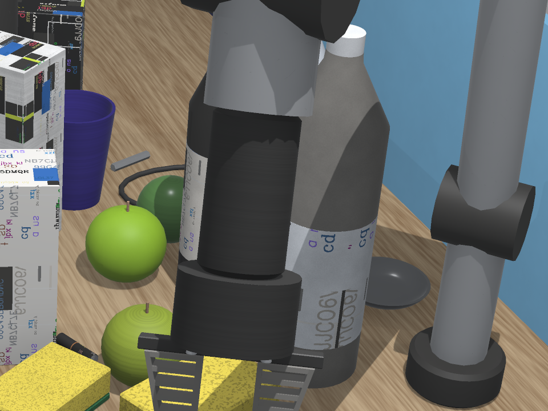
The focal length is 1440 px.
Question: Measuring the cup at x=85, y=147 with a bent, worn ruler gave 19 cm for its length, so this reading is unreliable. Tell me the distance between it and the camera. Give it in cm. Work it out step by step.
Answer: Real span ≈ 11.9 cm
Endpoints: (87, 208), (90, 91)
Apparent span = √((90 − 87)² + (208 − 91)²) = 117 px
Depth = focal length × real span ÷ apparent span = 1440 × 11.9 ÷ 117 = 146.5 cm
